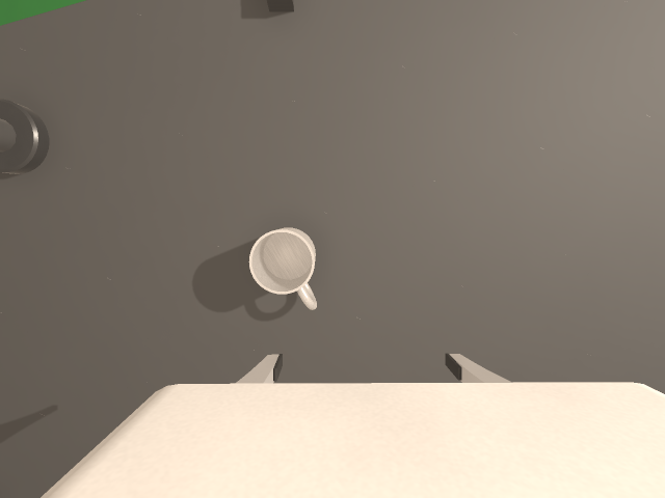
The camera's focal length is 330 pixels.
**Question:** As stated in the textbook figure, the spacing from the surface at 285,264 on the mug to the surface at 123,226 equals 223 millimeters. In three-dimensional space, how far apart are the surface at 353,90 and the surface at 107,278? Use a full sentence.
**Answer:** The Euclidean distance from the surface at 353,90 to the surface at 107,278 measures 419 millimeters.

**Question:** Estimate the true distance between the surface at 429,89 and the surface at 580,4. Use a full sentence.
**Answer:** The straight-line distance between the surface at 429,89 and the surface at 580,4 is 229 millimeters.

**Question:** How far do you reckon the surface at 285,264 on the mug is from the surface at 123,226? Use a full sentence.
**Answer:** The 3D distance between the surface at 285,264 on the mug and the surface at 123,226 comes to 223 millimeters.

